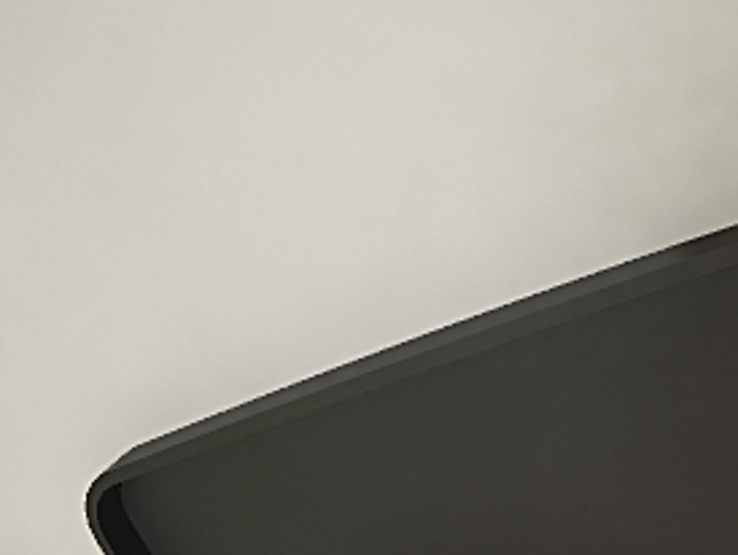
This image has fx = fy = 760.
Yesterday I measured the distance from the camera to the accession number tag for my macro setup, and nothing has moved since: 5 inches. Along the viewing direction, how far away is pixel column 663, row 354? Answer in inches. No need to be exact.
7 inches
